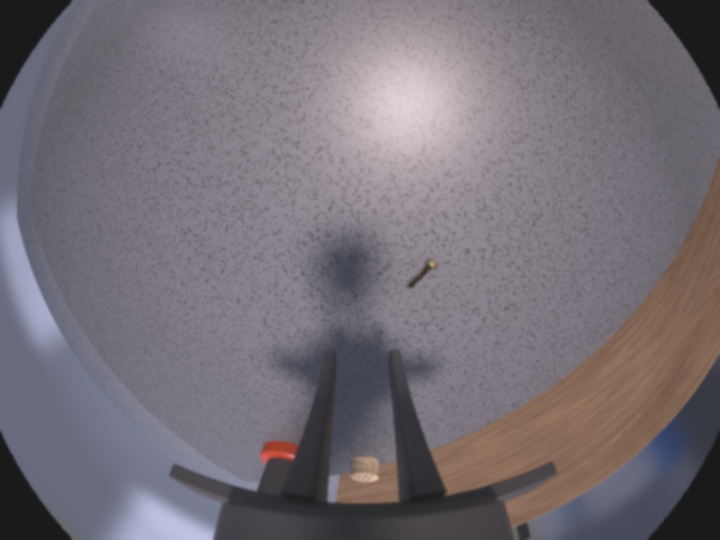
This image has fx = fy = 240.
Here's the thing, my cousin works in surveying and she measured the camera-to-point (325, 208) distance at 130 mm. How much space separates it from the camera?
130 mm
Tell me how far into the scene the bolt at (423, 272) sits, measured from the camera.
134 mm
